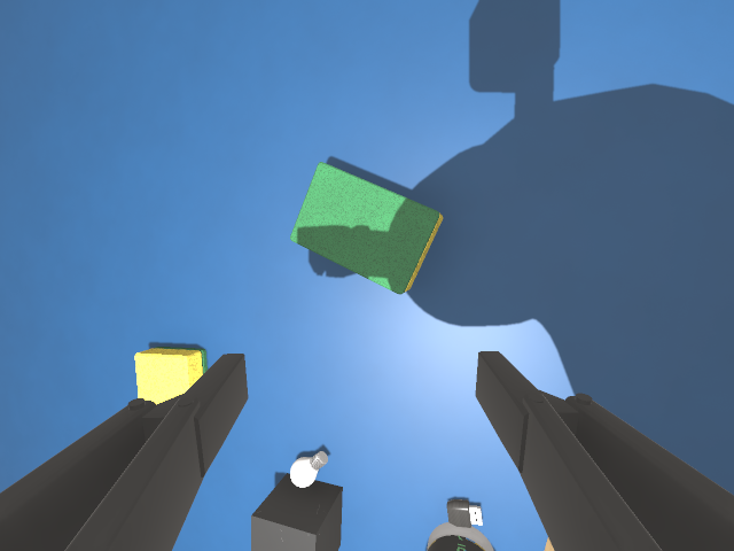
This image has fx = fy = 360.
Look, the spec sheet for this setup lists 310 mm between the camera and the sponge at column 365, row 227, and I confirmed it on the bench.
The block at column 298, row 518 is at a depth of 332 mm.
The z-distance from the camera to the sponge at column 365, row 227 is 310 mm.
